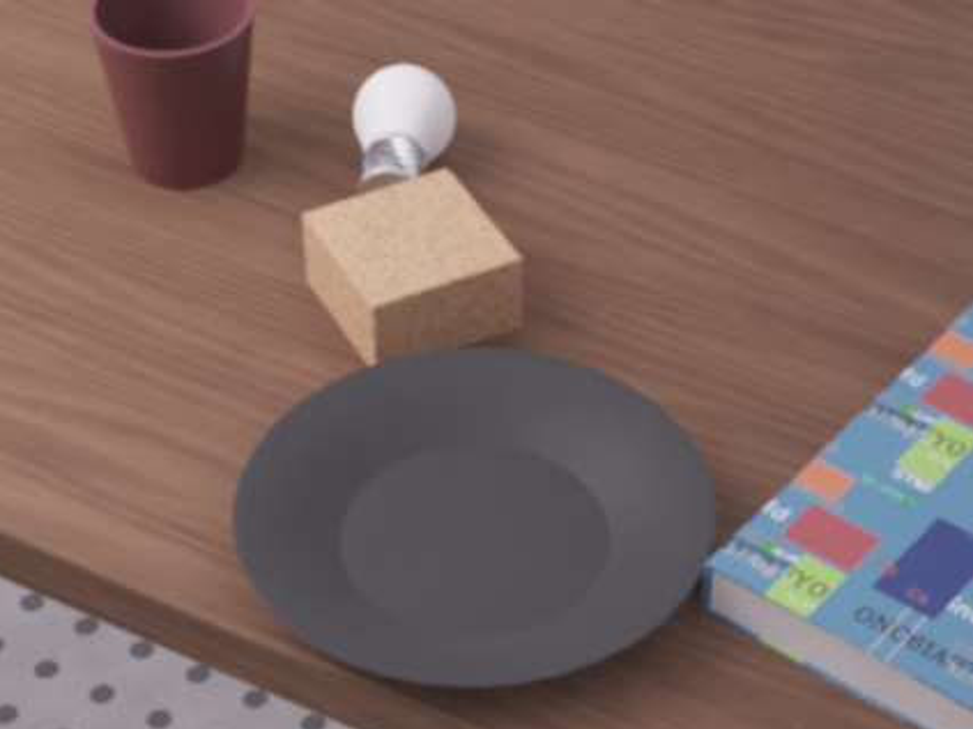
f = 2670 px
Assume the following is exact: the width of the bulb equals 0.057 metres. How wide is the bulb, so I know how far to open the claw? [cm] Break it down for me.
True size = 5.7 cm (your figure)
There's nothing to calculate: the width is 5.7 cm.
